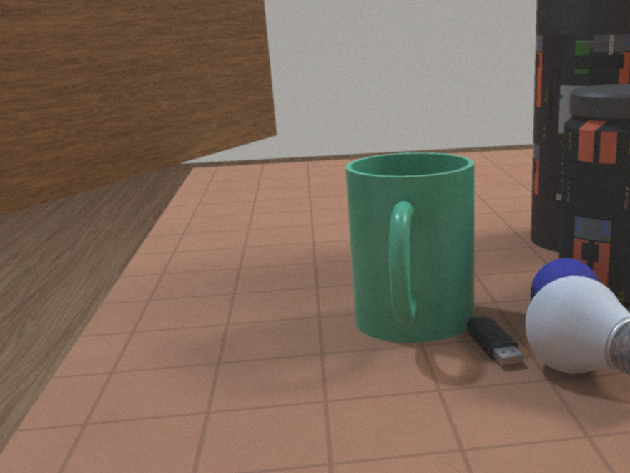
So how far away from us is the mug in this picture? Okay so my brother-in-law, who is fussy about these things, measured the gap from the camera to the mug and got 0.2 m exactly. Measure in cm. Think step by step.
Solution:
Distance = 20.0 cm (from the question)
There's nothing to calculate: the depth is 20.0 cm.
